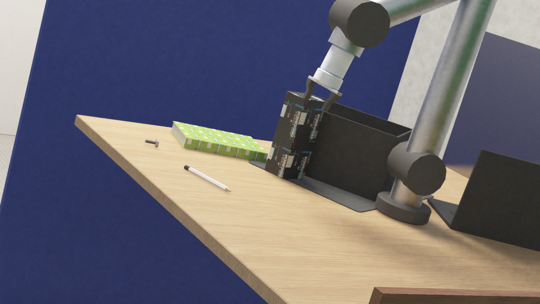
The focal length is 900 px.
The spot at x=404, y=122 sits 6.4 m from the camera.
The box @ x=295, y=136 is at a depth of 2.1 m.
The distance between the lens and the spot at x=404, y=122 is 6.4 m.
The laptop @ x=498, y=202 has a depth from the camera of 2.1 m.
